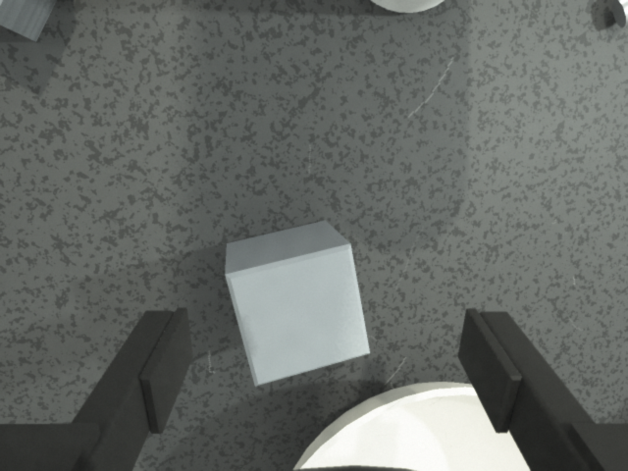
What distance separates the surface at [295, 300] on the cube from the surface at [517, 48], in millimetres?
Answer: 135 millimetres
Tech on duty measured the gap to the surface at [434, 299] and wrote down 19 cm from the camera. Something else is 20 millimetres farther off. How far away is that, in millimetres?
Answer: 210 millimetres
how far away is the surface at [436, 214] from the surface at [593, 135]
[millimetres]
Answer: 81 millimetres
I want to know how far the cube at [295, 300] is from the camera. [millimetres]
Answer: 133 millimetres
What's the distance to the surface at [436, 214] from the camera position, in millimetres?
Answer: 180 millimetres
